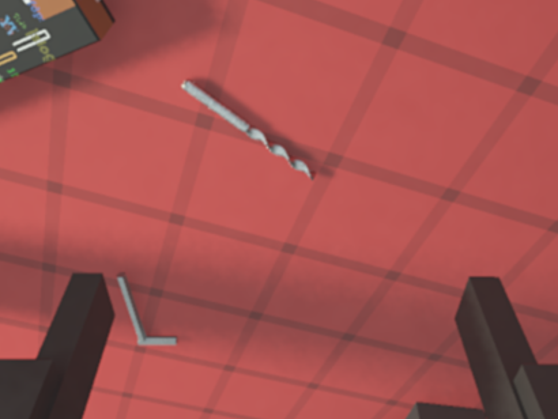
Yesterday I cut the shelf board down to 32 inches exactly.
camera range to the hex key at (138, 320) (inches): 11.9
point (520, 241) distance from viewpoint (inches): 10.1
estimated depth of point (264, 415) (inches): 14.8
